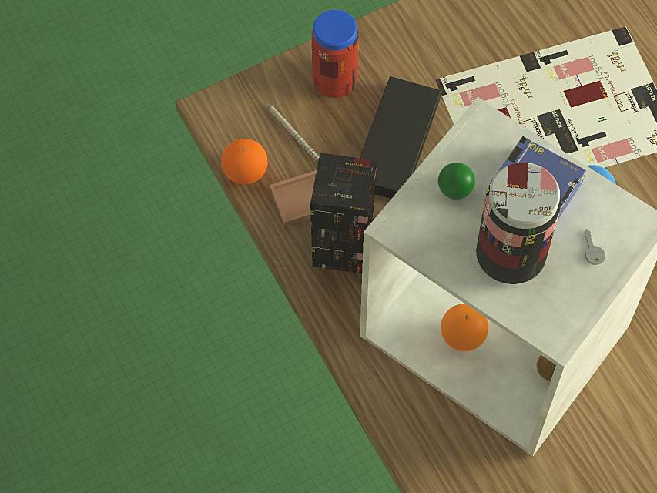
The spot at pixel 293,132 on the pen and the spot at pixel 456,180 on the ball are 0.5 meters apart.
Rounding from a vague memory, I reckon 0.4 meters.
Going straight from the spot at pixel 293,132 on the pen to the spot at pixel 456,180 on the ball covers 0.5 meters.
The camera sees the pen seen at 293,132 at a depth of 2.2 meters.
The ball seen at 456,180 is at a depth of 1.8 meters.
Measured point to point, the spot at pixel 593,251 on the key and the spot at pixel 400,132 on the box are 0.5 meters apart.
